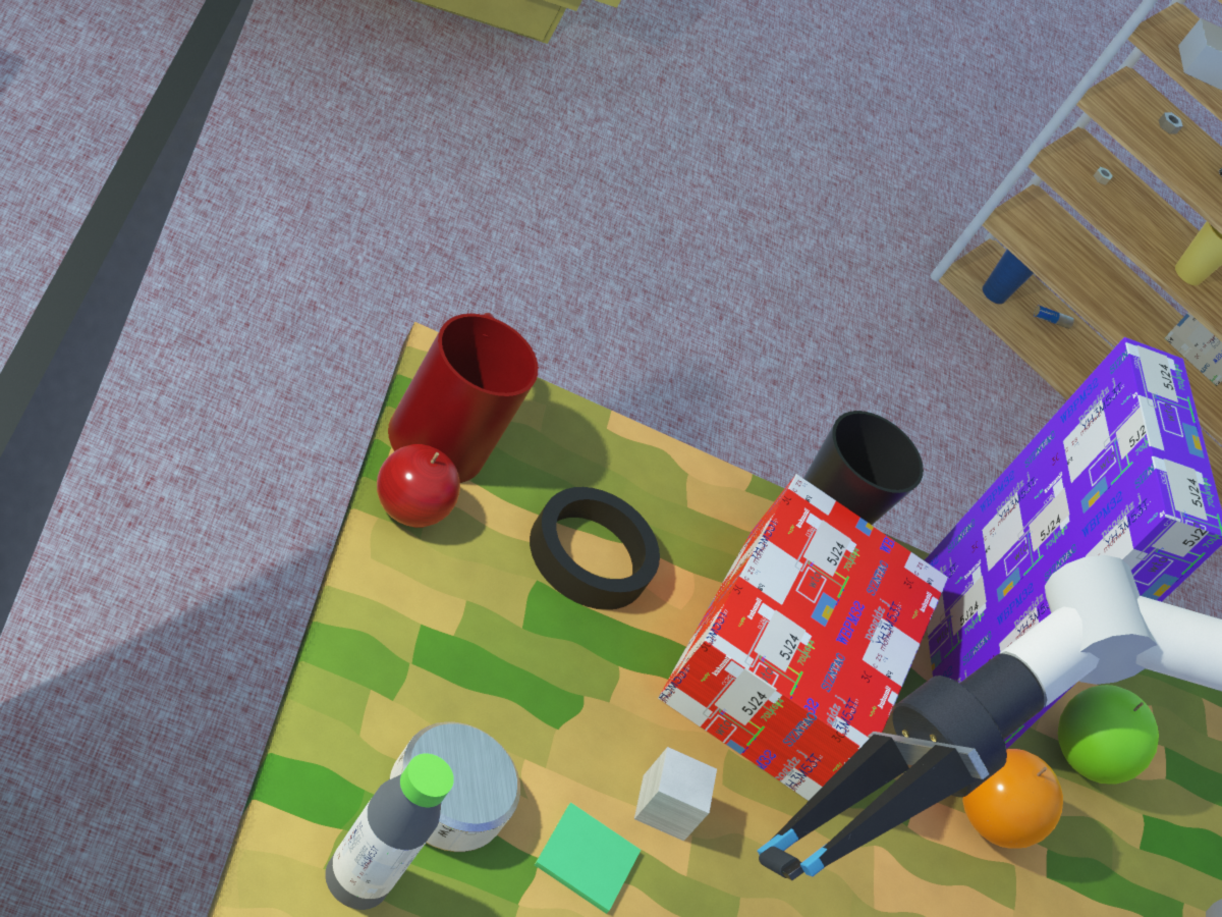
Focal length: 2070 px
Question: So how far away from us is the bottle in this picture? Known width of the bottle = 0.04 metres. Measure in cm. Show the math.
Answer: Physical size = 4.0 cm (given)
Endpoints: (363, 811), (419, 850)
Apparent size = √((419 - 363)² + (850 - 811)²) = 68 px
Distance from the camera = focal length × physical size / apparent size = 2070 × 4.0 / 68 = 121.8 cm
